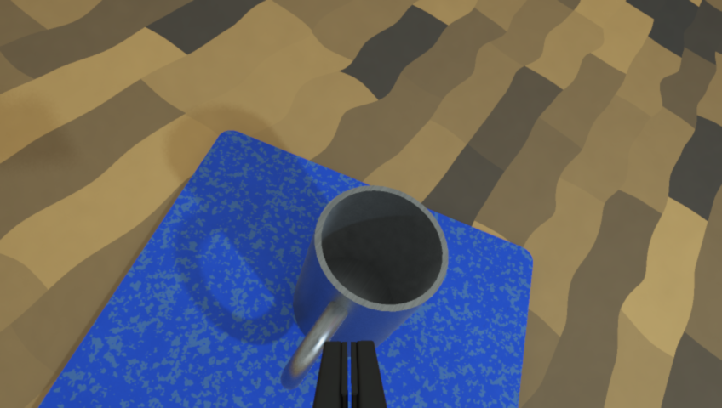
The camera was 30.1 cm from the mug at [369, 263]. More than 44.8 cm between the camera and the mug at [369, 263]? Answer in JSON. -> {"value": false}
